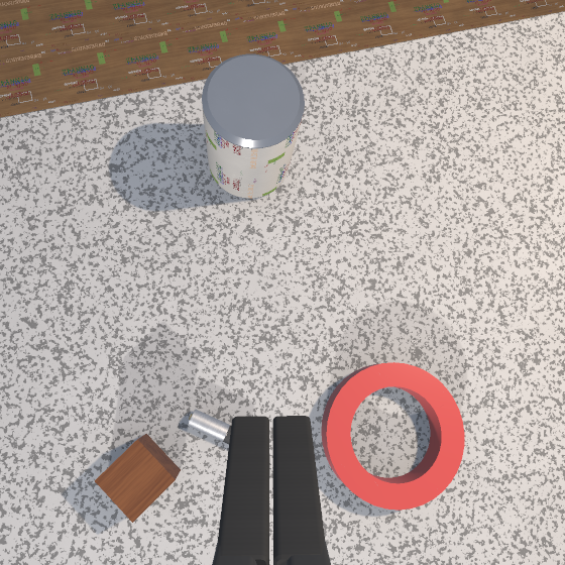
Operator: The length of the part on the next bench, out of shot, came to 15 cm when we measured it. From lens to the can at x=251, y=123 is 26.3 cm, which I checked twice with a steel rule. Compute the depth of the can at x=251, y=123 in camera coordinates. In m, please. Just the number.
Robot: 0.263
